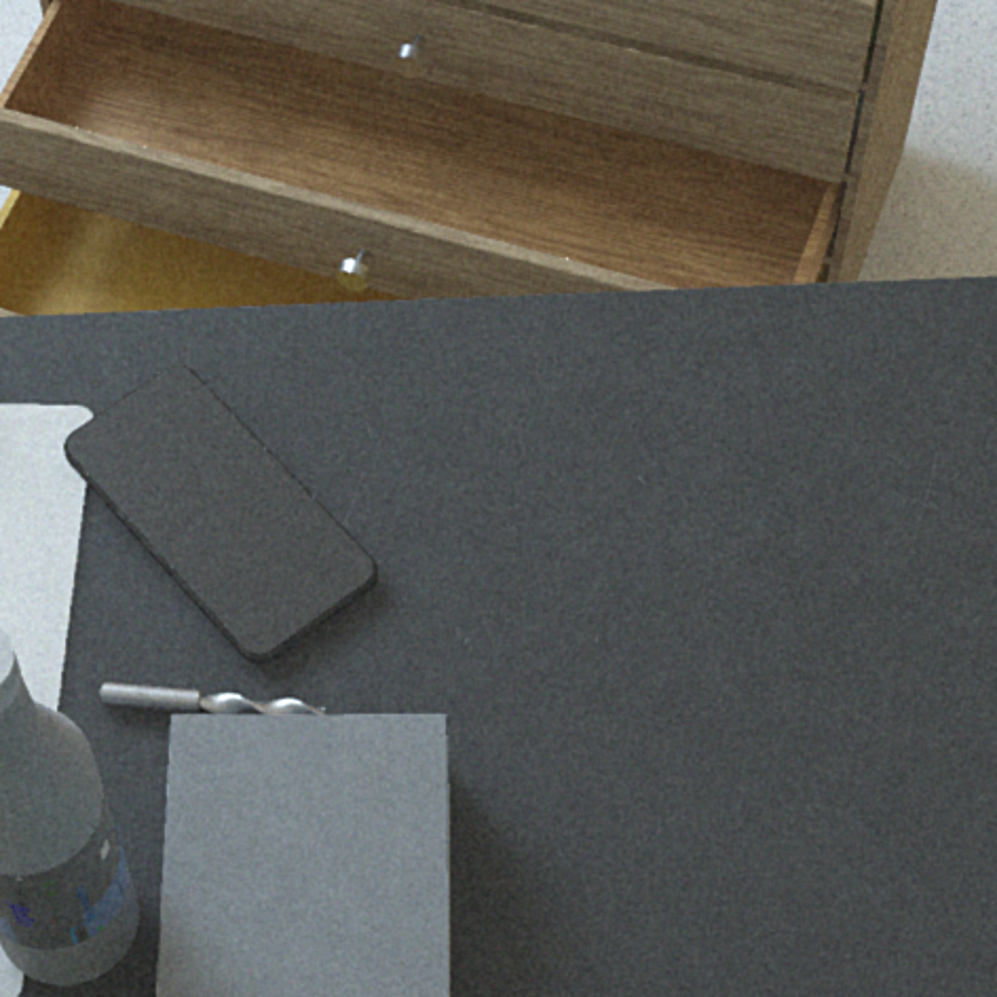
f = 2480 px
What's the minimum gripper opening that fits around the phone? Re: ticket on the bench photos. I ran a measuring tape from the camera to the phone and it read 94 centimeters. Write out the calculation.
Depth: about 94.0 cm (as stated)
Edge pixels: (160, 565), (278, 460)
Size in the image = sqrt((278 - 160)^2 + (565 - 460)^2) = 158 px
Actual size = depth * size in the image / focal length = 94.0 * 158 / 2480 = 6.0 cm
